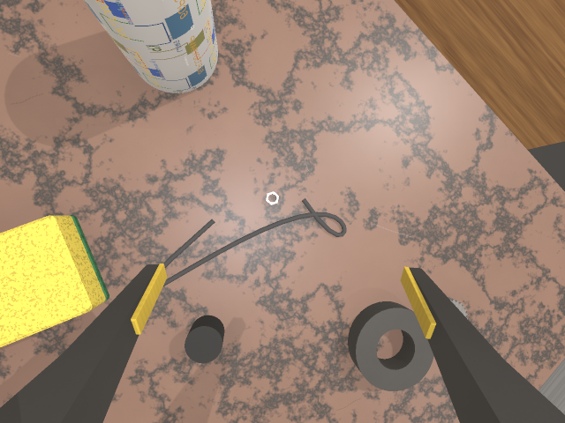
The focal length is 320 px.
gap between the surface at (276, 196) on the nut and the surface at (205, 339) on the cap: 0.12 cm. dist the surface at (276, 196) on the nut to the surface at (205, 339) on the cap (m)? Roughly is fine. About 0.12 metres, going by the photo. Is 0.12 cm a typo?
